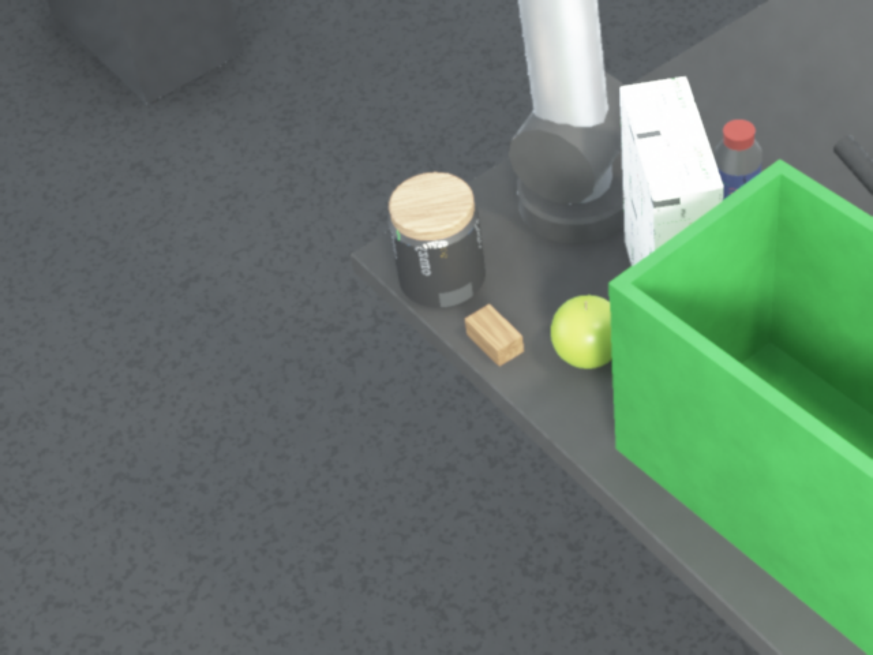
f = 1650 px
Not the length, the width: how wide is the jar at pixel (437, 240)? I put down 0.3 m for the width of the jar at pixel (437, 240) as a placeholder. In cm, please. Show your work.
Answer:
Distance ≈ 157.6 cm
Edge pixels: (393, 245), (480, 234)
Size in pixels = √((480 - 393)² + (245 - 234)²) = 88 px
Real size = distance × size in pixels / focal length = 157.6 × 88 / 1650 = 8.4 cm
